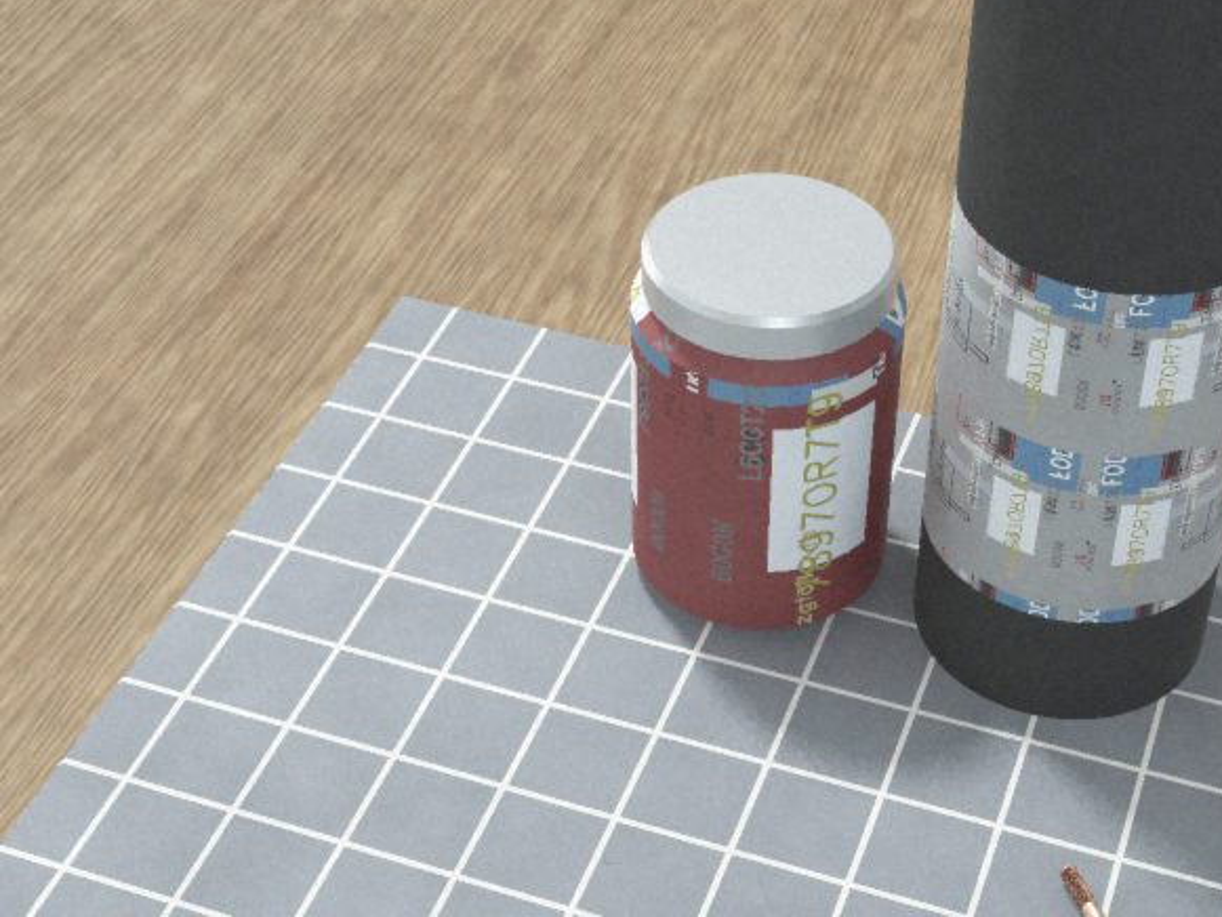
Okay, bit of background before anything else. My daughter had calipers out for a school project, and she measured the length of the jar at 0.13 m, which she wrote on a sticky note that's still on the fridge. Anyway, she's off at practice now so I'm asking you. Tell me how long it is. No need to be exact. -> The stated value is 0.13 m.
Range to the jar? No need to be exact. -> 0.63 m from the camera.
